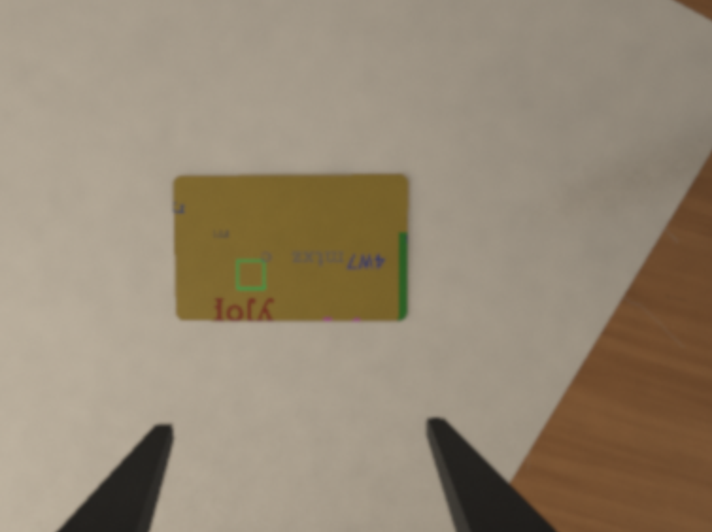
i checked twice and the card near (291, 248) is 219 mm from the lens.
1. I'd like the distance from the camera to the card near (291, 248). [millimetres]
219 mm.
